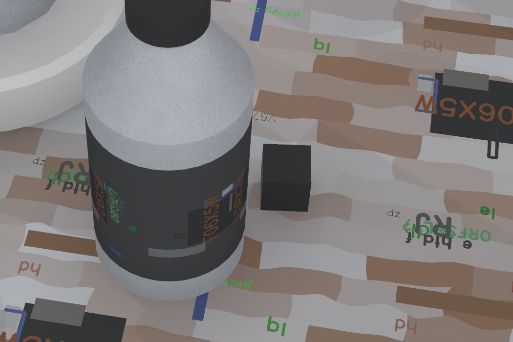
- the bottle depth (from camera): 49 centimeters
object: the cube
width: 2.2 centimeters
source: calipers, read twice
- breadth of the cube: 2.2 centimeters
